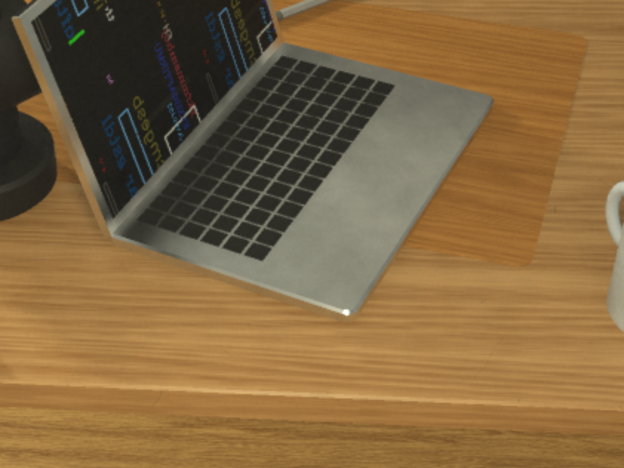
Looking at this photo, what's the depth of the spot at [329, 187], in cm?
112.9 centimeters
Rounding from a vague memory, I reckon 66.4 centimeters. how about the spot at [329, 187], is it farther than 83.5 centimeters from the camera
yes
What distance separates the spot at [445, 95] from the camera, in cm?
123.2 centimeters
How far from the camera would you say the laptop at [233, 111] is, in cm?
120.7 centimeters
